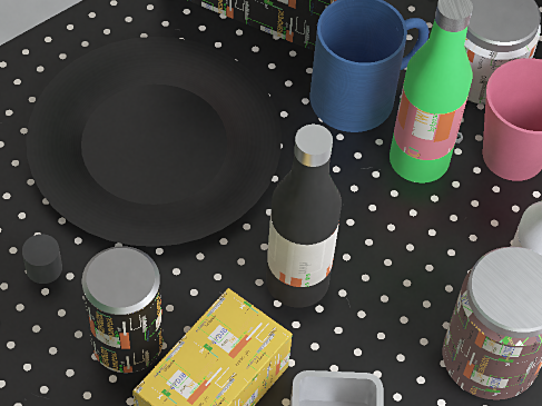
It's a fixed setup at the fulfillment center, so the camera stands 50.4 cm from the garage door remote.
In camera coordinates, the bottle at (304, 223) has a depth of 118 cm.
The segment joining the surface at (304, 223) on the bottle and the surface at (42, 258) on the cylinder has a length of 26.1 cm.
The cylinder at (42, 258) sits 128 cm from the camera.
